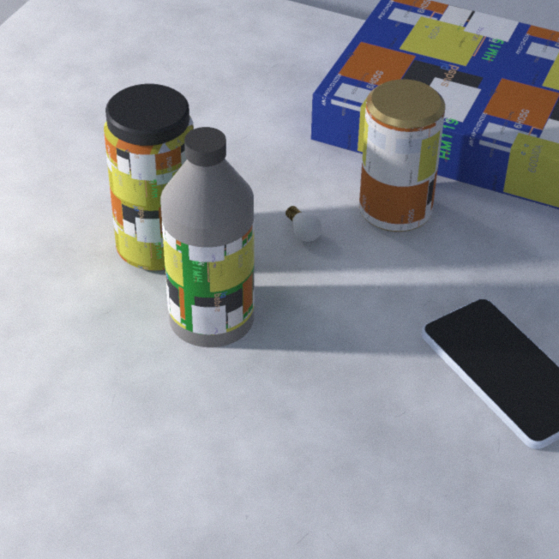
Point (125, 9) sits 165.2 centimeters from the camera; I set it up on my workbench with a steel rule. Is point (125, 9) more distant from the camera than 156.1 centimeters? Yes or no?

Yes.

